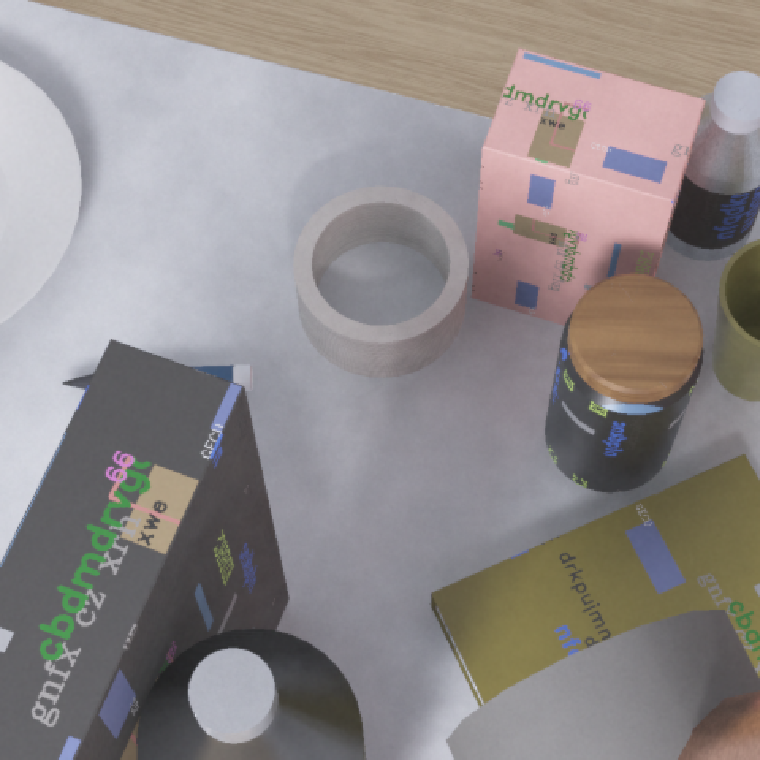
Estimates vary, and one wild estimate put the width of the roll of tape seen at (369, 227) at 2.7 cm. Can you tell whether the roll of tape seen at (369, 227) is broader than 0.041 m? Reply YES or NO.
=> YES.
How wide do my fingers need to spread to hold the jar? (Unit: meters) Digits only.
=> 0.069
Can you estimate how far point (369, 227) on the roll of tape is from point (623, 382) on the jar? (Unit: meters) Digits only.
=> 0.227
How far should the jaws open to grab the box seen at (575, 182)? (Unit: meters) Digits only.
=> 0.097
